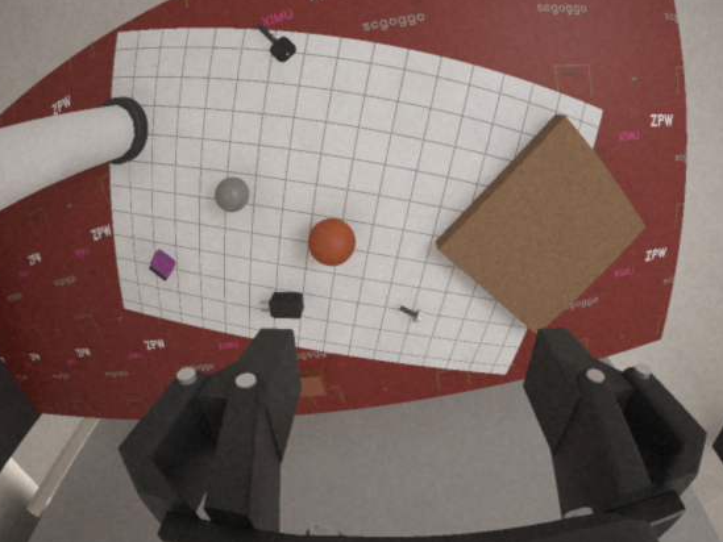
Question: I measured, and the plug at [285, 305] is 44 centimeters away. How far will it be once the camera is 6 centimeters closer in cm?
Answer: 38 centimeters

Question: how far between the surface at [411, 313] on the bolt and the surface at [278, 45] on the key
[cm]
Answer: 34.6 centimeters

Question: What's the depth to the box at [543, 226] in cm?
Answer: 38.4 centimeters

